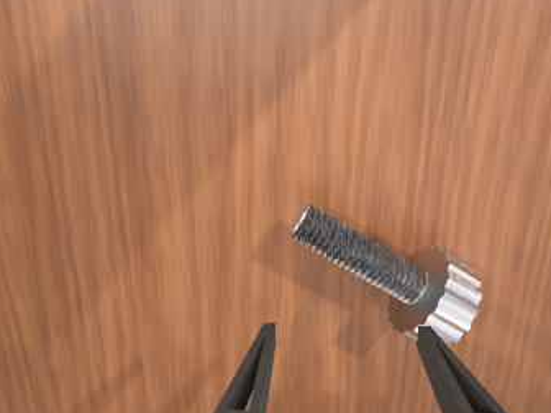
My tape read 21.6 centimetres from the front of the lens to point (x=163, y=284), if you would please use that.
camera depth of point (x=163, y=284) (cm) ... 21.6
